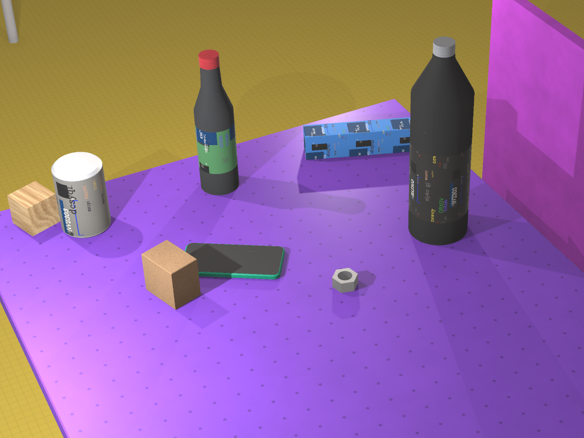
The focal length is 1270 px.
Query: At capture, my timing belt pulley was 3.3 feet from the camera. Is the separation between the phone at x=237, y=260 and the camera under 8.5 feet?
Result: Yep.
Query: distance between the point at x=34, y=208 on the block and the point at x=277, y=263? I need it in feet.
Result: 1.2
